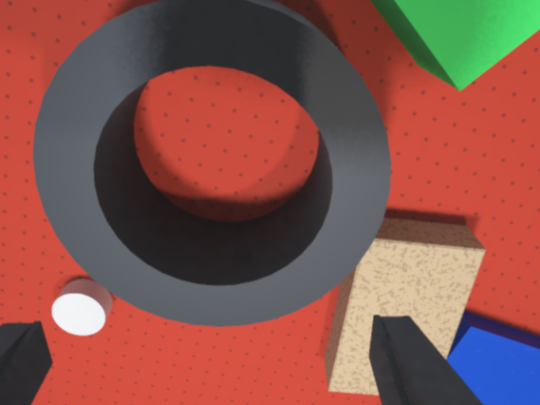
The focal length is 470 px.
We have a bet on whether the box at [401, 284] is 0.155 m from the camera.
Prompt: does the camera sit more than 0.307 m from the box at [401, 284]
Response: nope

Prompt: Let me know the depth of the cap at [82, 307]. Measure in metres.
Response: 0.216

